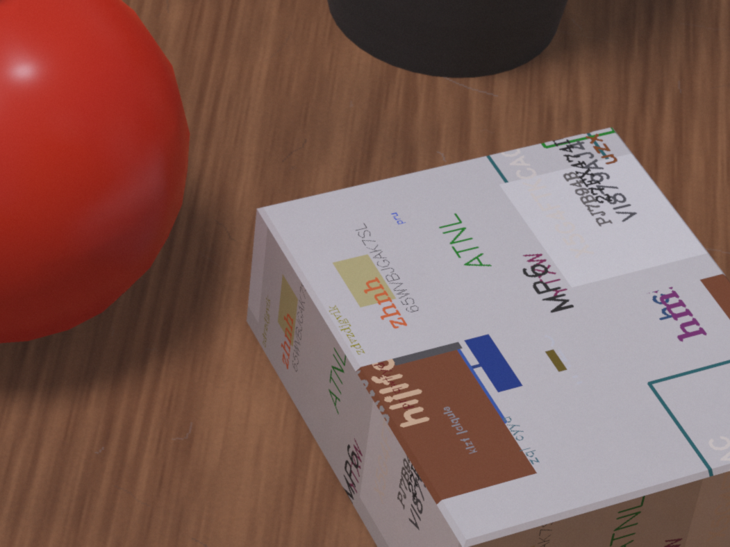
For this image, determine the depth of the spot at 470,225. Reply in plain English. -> I'd say 46.2 cm.
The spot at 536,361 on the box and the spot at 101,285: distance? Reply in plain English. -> Just about 7.4 cm.
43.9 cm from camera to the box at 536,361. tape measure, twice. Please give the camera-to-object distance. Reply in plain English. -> It's 43.9 cm away.
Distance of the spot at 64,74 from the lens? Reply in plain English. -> Depth: 43.3 cm.
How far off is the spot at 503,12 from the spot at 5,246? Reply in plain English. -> It comes to 13.6 cm.
